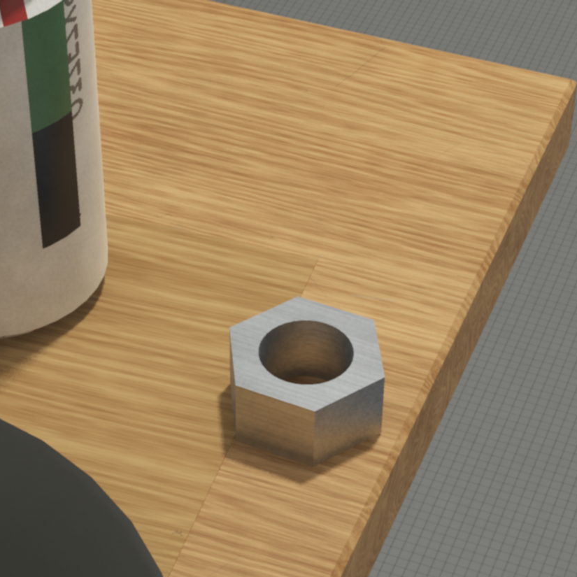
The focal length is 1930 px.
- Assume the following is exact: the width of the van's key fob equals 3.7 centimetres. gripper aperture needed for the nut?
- 4 centimetres.
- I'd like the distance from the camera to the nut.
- 48.8 centimetres.
